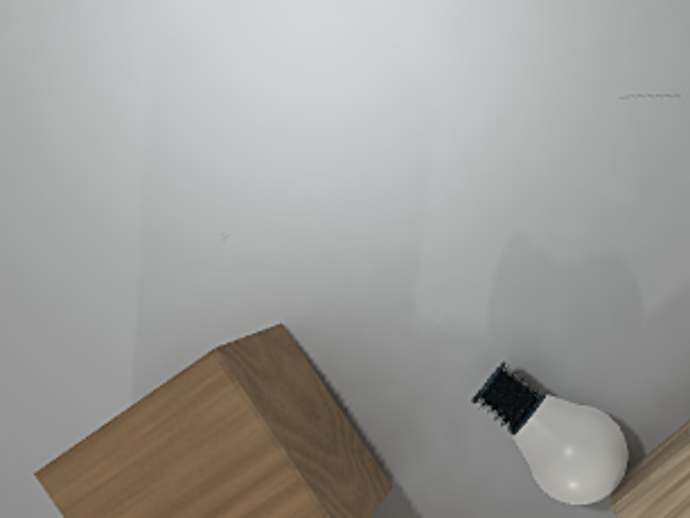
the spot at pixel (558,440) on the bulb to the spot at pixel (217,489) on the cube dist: 2.8 in
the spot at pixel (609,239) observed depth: 9.5 in
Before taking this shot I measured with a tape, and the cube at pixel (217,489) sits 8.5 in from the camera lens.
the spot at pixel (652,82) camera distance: 9.3 in
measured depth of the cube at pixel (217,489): 8.5 in
